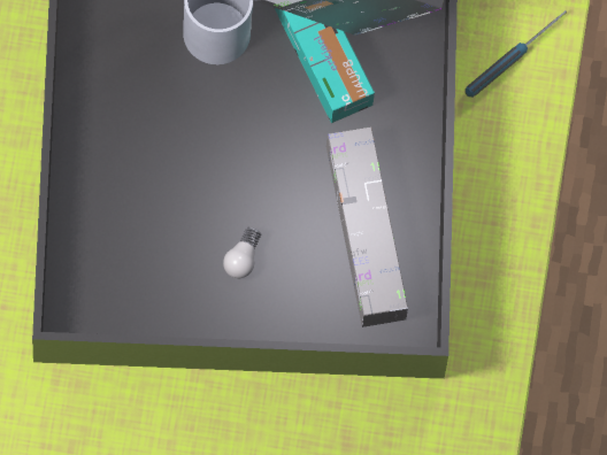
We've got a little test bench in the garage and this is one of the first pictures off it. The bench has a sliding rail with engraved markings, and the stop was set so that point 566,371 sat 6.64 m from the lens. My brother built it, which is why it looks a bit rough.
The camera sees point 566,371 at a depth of 6.64 m.
